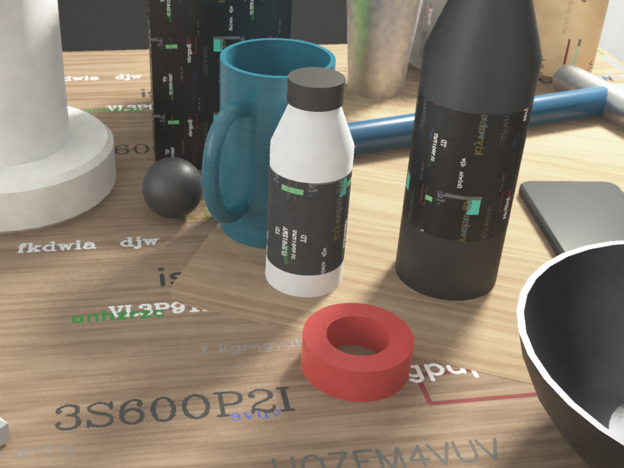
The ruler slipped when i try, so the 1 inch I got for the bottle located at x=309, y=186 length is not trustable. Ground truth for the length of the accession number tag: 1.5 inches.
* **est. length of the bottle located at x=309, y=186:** 5 inches.
